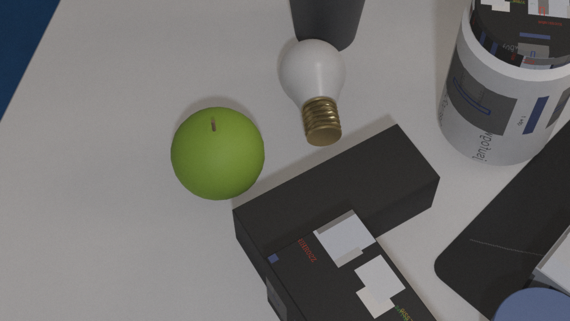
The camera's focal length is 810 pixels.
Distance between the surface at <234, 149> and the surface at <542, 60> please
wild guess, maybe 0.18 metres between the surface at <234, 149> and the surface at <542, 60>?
Between the surface at <234, 149> and the surface at <542, 60>, the distance is 0.195 metres.

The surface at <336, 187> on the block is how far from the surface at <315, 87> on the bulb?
Taking depth into account, the surface at <315, 87> on the bulb and the surface at <336, 187> on the block are 0.082 metres apart.

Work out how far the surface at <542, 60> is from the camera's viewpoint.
Along the camera's viewing axis, the surface at <542, 60> is 0.471 metres out.

